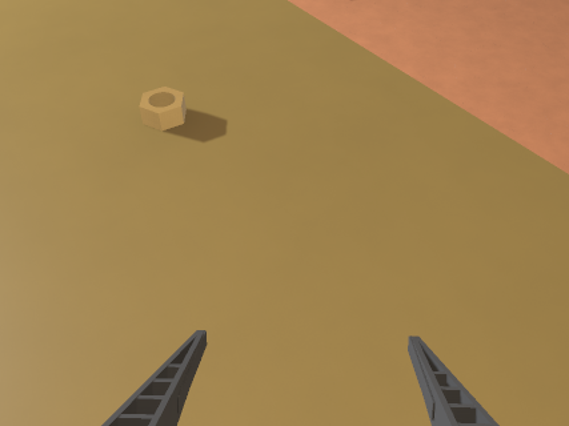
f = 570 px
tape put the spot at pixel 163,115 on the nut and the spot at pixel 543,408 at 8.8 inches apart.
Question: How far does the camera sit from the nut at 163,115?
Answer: 12 inches

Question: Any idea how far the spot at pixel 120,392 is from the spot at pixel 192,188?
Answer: 4.2 inches

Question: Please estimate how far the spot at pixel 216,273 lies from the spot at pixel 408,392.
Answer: 3.6 inches

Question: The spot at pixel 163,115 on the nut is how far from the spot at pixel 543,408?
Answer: 8.8 inches

